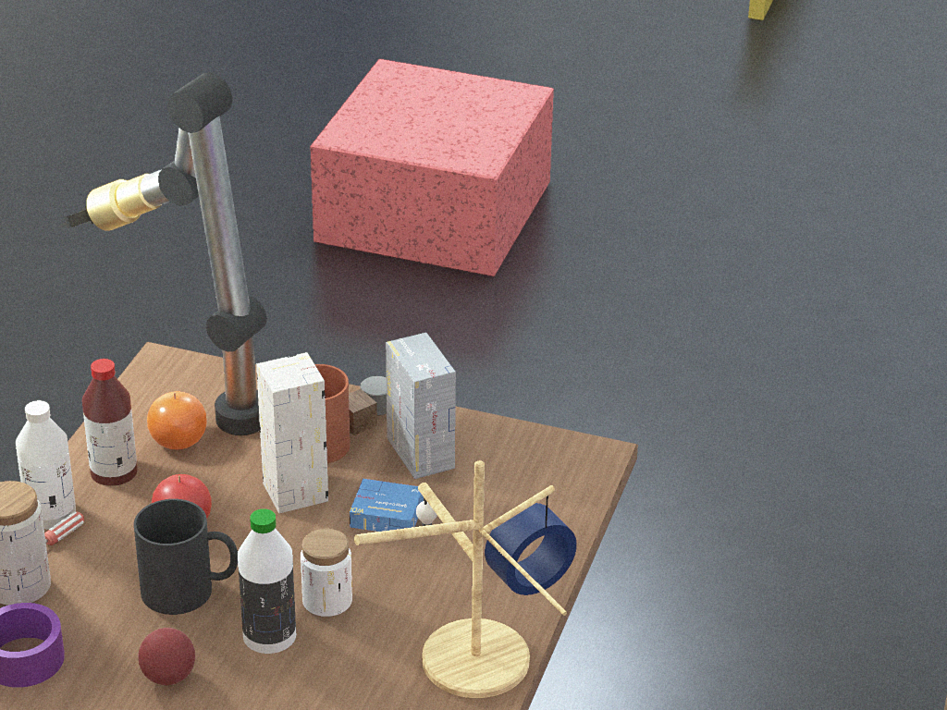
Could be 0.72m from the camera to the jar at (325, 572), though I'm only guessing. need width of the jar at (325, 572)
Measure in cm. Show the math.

Depth ≈ 261.7 cm
Edge pixels: (302, 573), (351, 571)
Span in pixels = √((351 − 302)² + (573 − 571)²) = 49 px
Focal length ≈ 2140 px
Actual span = depth × span in pixels ÷ focal length = 261.7 × 49 ÷ 2140 = 6.0 cm
